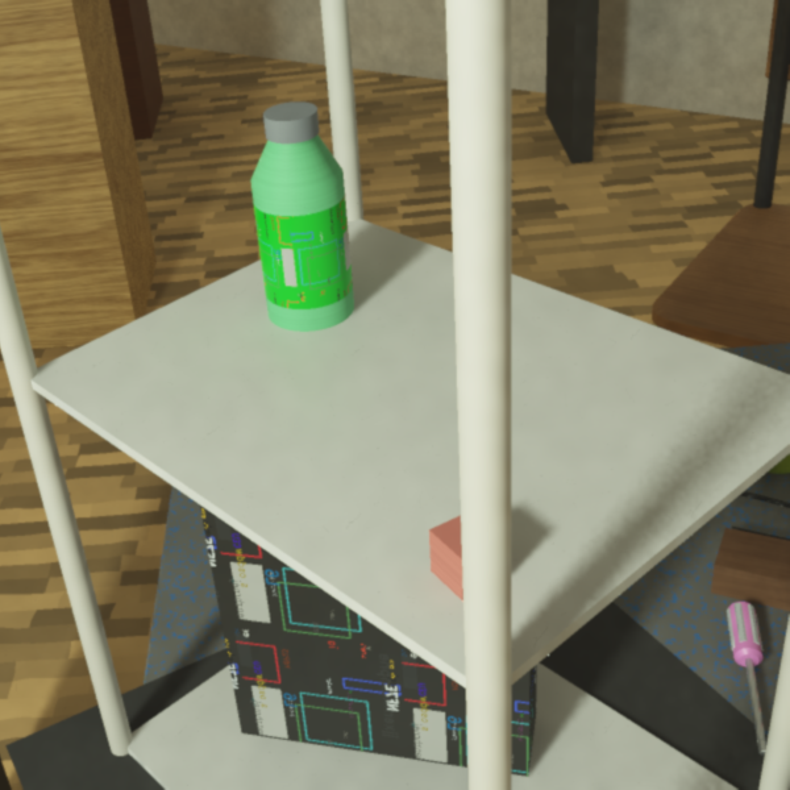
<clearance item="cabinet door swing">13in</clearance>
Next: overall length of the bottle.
~5.2in
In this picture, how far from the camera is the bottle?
~25.9in
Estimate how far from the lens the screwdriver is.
~33.6in
